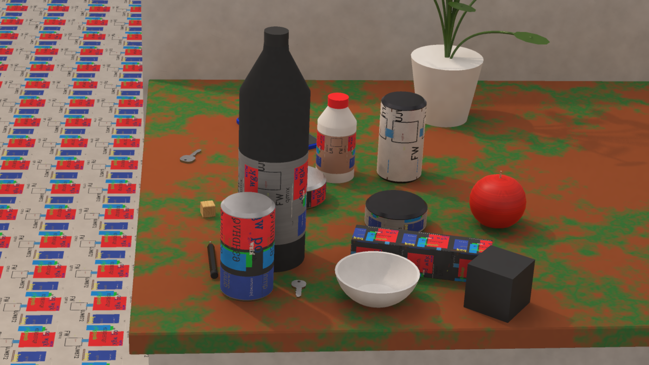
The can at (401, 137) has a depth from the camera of 6.4 feet.
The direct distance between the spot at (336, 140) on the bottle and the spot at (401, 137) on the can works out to 0.3 feet.
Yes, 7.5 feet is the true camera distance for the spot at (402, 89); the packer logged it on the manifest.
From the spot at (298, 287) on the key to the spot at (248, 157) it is 0.6 feet.
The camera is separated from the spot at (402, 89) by 7.5 feet.
